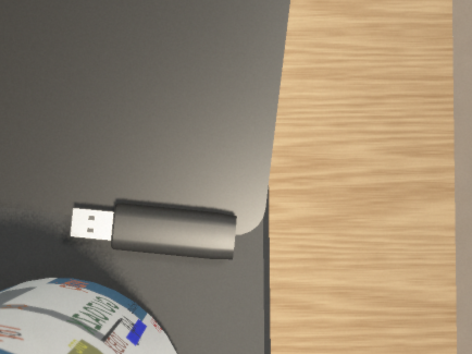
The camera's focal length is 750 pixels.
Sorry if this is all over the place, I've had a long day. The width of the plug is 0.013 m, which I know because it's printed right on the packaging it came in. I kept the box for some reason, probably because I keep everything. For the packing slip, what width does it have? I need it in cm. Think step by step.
Actual span = 1.3 cm (given)
There's nothing to calculate: the width is 1.3 cm.
